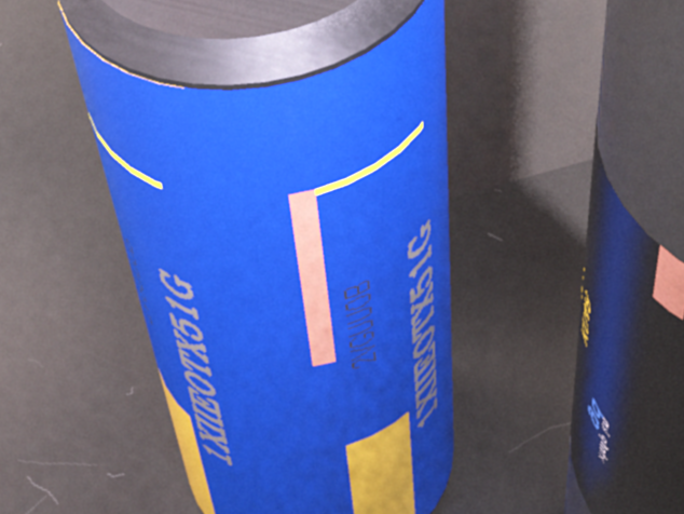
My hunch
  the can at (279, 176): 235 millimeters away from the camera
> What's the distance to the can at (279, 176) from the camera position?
The camera is 198 millimeters from the can at (279, 176).
